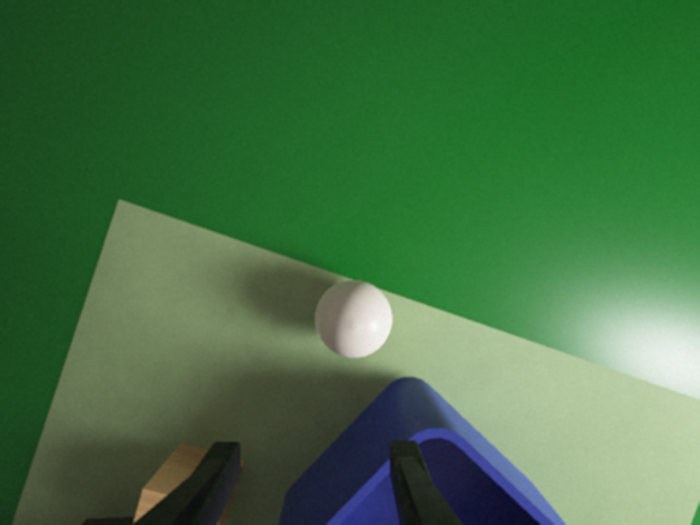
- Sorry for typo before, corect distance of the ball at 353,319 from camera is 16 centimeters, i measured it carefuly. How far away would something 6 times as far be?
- 96 centimeters
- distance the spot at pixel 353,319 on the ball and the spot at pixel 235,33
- 17.2 centimeters
